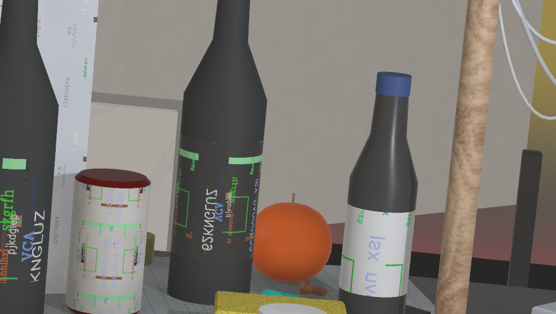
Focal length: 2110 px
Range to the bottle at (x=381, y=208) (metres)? 1.81 m
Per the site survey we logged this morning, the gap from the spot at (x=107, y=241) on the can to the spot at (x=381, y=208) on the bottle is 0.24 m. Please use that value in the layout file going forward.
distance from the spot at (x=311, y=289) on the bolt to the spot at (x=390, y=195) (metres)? 0.2 m
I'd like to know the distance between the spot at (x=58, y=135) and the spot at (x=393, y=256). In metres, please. 0.32 m
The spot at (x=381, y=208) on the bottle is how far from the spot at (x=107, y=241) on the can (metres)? 0.24 m
